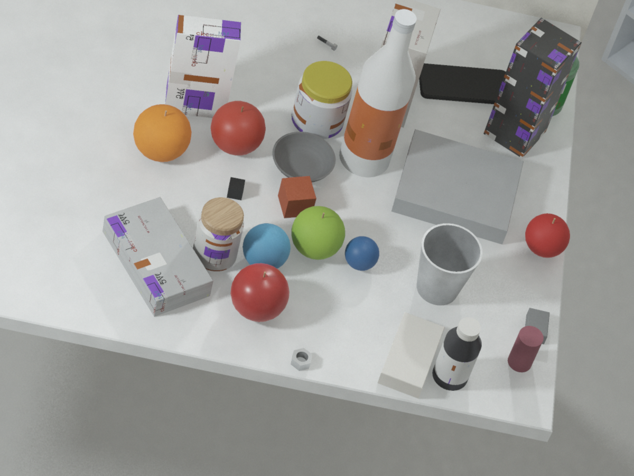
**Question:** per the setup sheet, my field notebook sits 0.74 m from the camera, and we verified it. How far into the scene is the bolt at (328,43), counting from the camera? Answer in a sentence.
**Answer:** It's roughly 3.04 m from the lens.

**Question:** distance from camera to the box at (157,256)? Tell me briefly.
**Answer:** Somewhere near 2.71 m.

